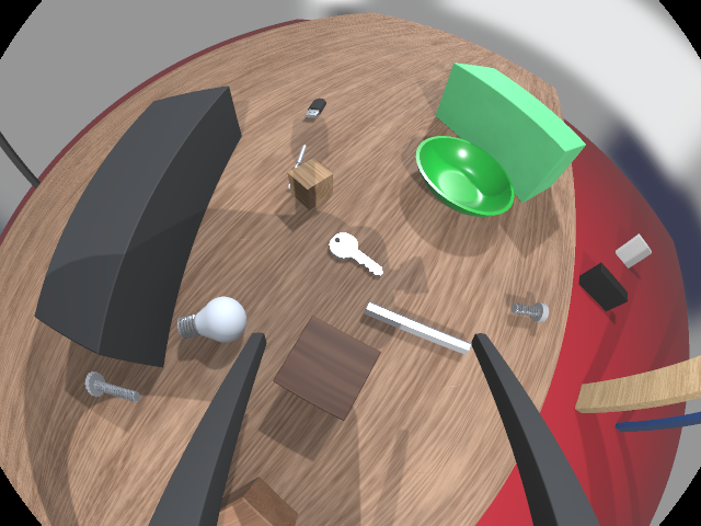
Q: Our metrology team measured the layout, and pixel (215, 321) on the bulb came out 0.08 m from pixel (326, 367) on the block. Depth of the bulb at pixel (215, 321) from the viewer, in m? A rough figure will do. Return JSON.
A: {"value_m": 0.15}
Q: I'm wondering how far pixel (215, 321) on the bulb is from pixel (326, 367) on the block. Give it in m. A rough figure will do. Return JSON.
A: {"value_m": 0.08}
